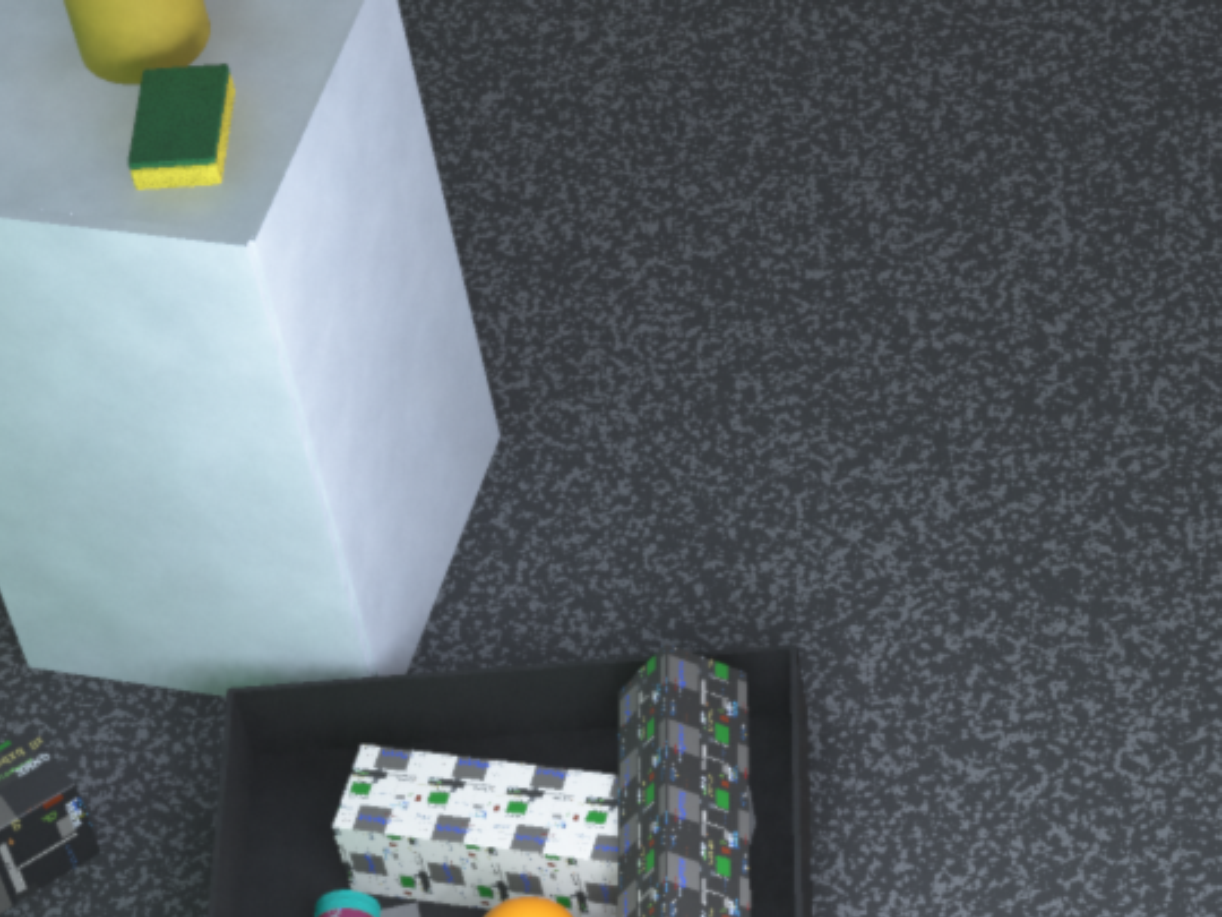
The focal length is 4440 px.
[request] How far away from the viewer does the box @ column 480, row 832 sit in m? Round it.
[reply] That's 3 metres.
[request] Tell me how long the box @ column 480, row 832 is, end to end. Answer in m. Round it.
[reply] Probably 0.2 metres.
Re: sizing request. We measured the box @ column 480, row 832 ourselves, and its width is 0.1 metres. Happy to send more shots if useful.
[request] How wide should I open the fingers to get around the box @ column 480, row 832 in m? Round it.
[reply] 0.1 metres wide.
